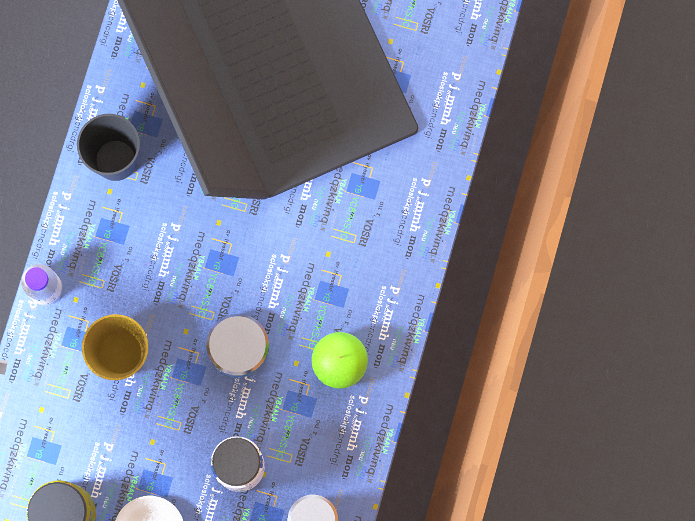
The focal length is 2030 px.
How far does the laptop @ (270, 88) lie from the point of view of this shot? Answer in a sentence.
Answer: Measured from the camera, the laptop @ (270, 88) is 2.85 meters away.
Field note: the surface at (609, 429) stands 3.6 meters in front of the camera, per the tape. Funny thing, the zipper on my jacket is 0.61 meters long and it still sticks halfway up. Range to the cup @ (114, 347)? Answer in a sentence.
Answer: The depth of the cup @ (114, 347) is 2.82 meters.
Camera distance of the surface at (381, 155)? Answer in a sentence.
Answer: Seen from the camera, the surface at (381, 155) lies at a depth of 2.87 meters.
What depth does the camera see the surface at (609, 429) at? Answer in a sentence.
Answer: Measured from the camera, the surface at (609, 429) is 3.6 meters away.
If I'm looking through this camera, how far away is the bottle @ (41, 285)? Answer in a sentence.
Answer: The bottle @ (41, 285) is at a depth of 2.74 meters.
